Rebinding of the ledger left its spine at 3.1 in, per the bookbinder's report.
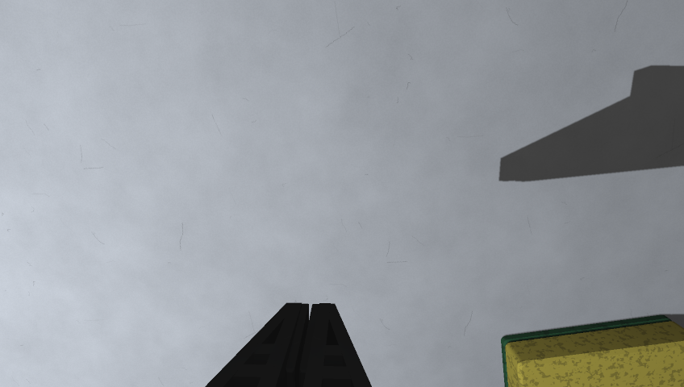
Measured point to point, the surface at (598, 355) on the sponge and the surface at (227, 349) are 10 in apart.
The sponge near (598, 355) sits 8 in from the camera.
